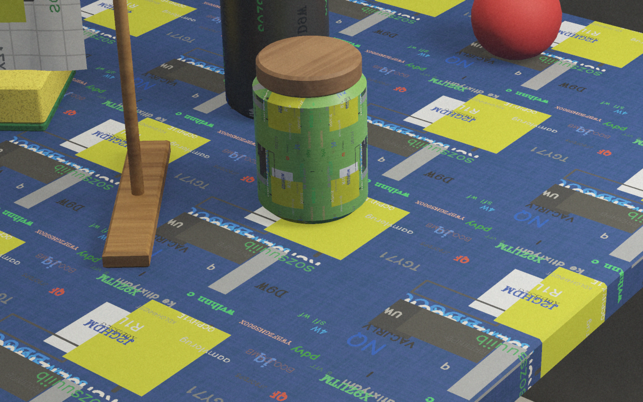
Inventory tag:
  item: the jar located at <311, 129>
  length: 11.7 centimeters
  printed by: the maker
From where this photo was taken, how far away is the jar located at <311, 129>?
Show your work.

Physical size ≈ 11.7 cm, as given
Edge pixels: (307, 35), (313, 223)
Size in pixels = √((313 − 307)² + (223 − 35)²) = 188 px
Focal length ≈ 1550 px
Distance = focal length × physical size / size in pixels = 1550 × 11.7 / 188 = 96.5 cm
